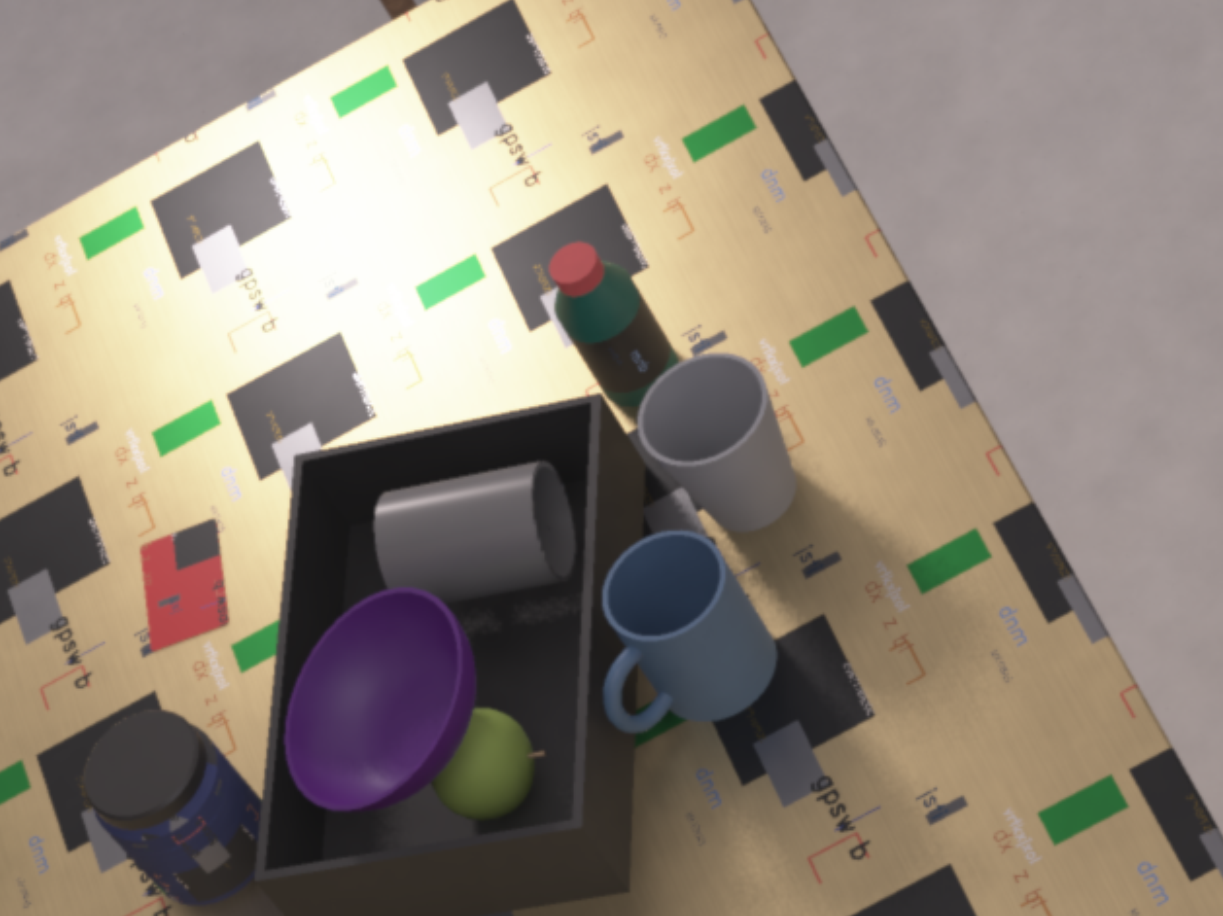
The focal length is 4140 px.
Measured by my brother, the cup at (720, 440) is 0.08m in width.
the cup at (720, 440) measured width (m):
0.08
